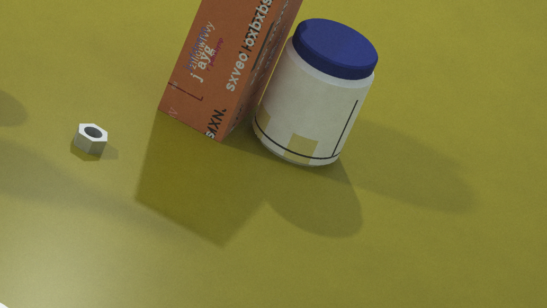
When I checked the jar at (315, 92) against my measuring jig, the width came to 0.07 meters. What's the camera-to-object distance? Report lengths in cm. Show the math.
Physical size ≈ 7.0 cm, as given
Opposite edges: (273, 73), (358, 112)
Size in pixels = √((358 − 273)² + (112 − 73)²) = 94 px
Focal length ≈ 2990 px
Depth = focal length × physical size / size in pixels = 2990 × 7.0 / 94 = 222.7 cm
